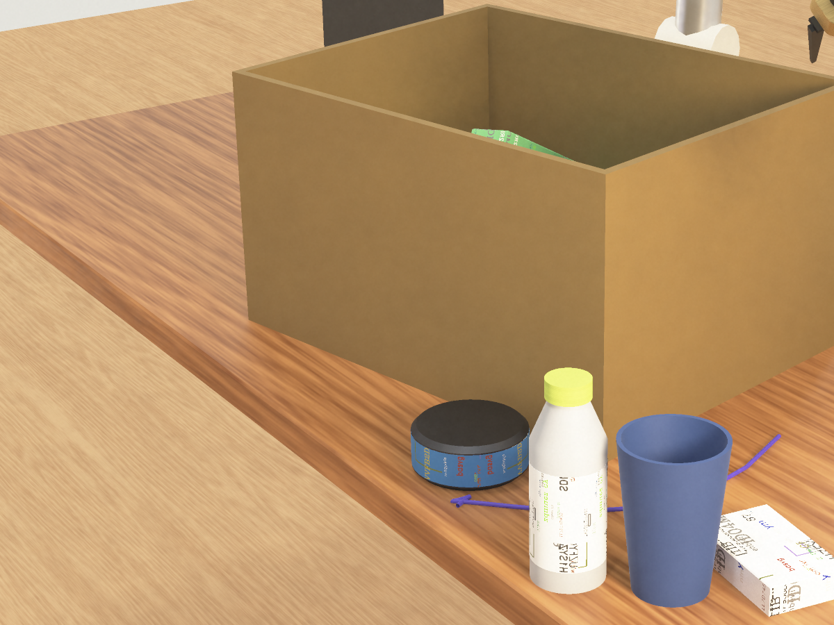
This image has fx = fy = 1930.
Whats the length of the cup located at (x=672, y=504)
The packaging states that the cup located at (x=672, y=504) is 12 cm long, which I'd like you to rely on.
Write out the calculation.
True span ≈ 12.0 cm (from the question)
No estimate is needed, so the answer is 12.0 cm.
